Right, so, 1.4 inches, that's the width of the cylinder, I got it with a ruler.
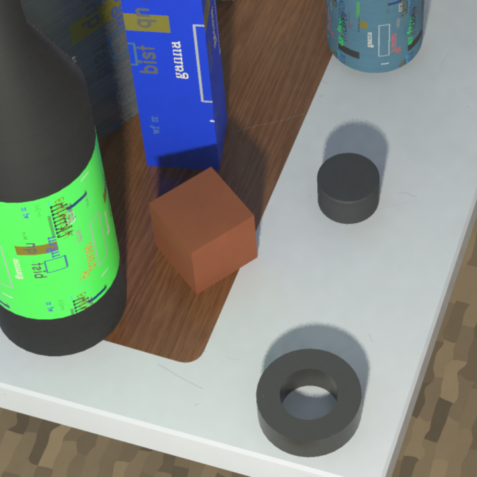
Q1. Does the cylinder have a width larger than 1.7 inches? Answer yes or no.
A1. no

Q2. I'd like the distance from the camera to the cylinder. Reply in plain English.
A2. That's 41.4 inches.

